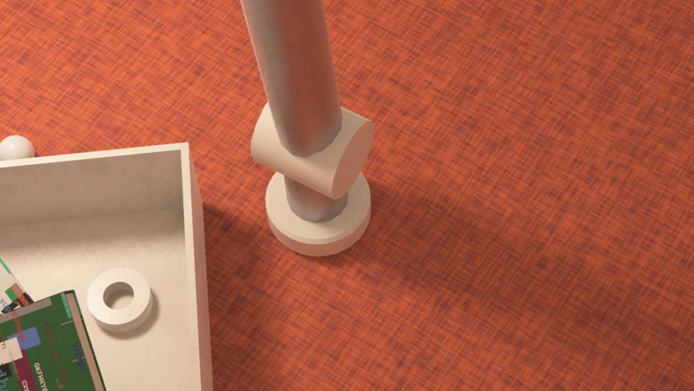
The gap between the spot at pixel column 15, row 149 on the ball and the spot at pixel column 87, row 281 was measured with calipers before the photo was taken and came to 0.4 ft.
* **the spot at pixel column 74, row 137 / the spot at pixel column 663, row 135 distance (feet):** 1.5
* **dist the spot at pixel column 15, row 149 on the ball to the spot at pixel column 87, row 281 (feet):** 0.4
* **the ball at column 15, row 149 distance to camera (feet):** 3.4
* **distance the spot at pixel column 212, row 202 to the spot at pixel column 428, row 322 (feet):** 0.6
